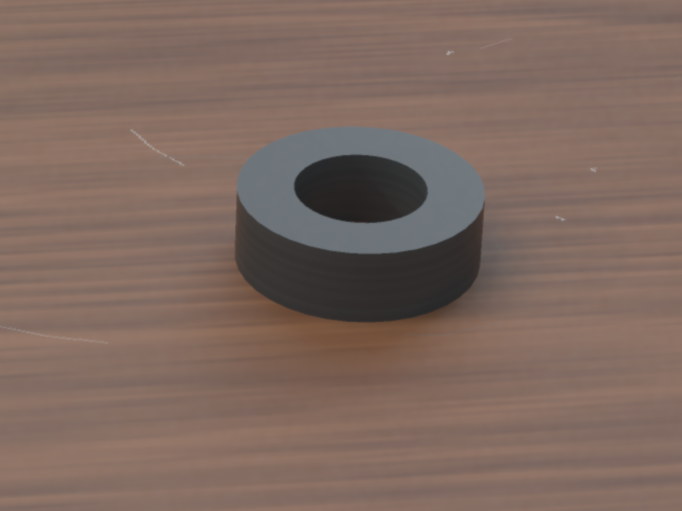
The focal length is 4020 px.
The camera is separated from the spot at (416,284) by 94 cm.
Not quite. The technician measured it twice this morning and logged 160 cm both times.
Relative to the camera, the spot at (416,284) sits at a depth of 160 cm.
